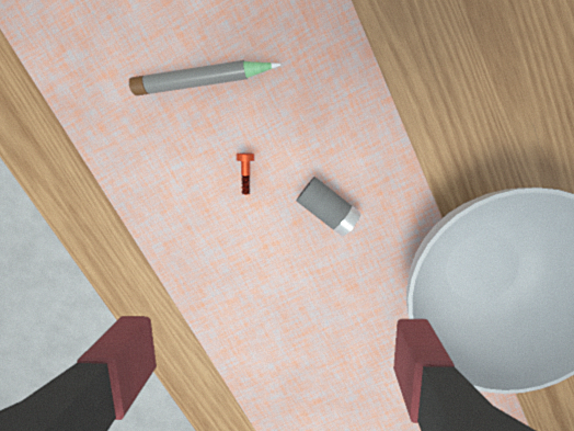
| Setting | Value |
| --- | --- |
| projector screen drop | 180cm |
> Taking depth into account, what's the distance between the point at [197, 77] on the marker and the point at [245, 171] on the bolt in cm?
Approximately 8cm
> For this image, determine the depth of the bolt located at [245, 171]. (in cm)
Approximately 30.8cm
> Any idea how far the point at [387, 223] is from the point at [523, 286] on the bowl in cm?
Approximately 13.7cm
